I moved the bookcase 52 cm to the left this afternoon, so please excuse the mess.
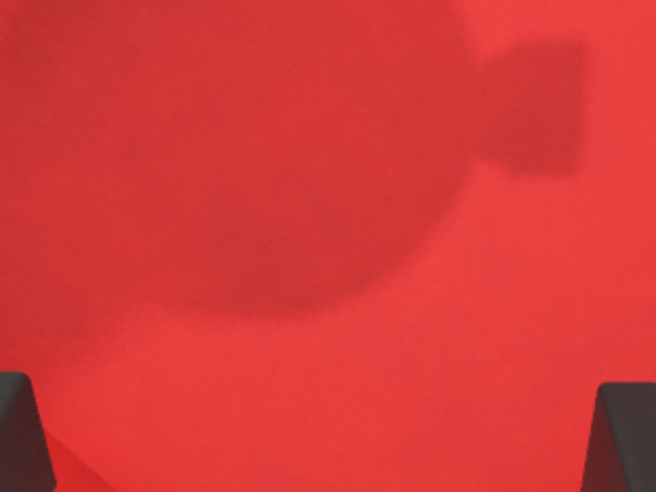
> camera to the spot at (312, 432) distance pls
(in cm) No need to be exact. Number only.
27
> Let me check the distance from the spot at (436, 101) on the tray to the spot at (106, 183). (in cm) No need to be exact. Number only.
10
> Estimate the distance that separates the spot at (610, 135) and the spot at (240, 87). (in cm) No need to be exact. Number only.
11
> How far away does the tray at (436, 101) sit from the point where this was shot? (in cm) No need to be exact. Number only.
23
